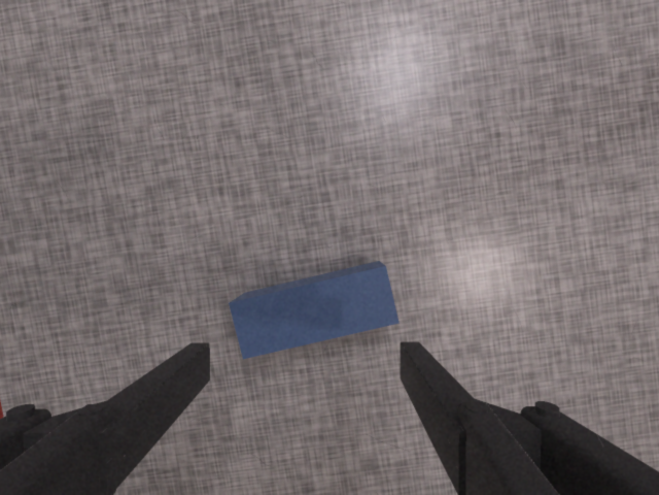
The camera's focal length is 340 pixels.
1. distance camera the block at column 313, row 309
0.18 metres
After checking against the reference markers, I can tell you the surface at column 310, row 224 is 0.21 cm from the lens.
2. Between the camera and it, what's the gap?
That 0.21 cm doesn't fit this picture. I'd estimate 0.21 metres.
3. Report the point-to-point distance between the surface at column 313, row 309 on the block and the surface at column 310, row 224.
0.06 metres
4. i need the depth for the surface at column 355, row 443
0.22 metres
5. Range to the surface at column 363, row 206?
0.21 metres
